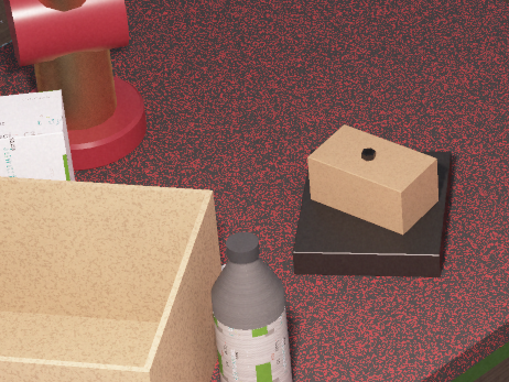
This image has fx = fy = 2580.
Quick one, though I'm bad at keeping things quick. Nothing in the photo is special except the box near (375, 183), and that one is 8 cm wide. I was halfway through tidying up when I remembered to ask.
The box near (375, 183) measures 8 cm across.
